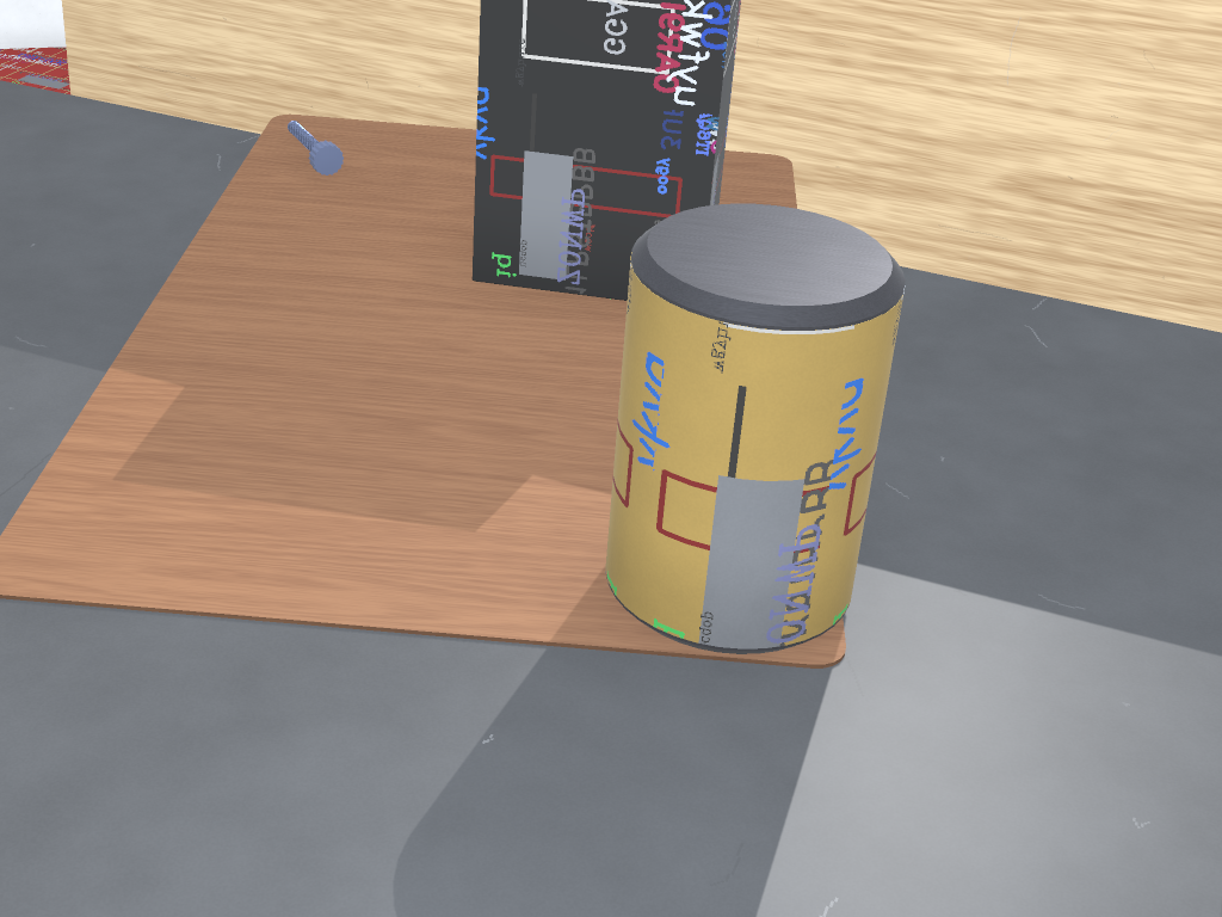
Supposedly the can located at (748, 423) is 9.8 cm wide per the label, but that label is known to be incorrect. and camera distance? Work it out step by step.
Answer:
Actual size ≈ 7.2 cm
Edge pixels: (618, 407), (876, 450)
Apparent size = √((876 - 618)² + (450 - 407)²) = 262 px
Focal length ≈ 1710 px
Distance = focal length × actual size / apparent size = 1710 × 7.2 / 262 = 47.0 cm
